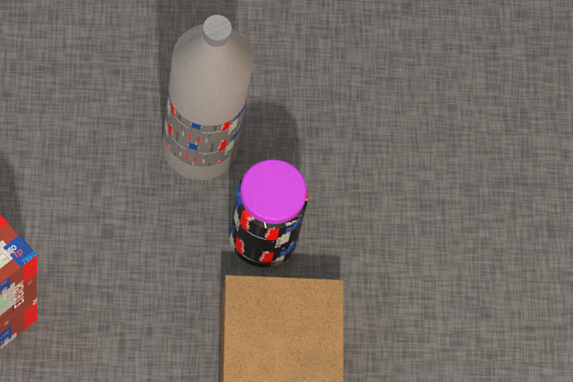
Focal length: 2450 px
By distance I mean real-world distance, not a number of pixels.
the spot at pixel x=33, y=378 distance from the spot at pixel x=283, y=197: 0.35 metres
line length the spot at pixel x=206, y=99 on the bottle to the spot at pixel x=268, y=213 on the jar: 0.15 metres
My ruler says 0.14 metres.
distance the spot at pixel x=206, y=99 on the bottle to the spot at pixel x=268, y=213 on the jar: 0.14 metres
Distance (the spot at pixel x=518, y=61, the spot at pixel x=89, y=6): 0.5 metres
